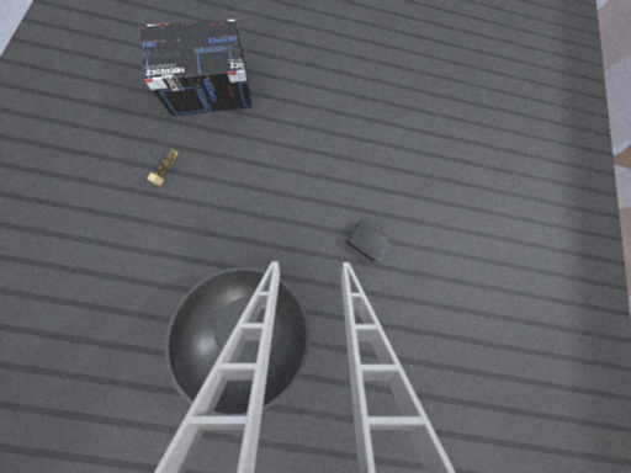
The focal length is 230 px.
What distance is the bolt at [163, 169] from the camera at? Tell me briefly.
Approximately 240 mm.
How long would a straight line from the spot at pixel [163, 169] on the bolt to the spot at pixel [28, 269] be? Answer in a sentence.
It comes to 156 mm.
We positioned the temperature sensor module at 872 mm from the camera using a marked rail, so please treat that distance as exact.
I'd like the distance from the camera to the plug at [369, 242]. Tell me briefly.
243 mm.
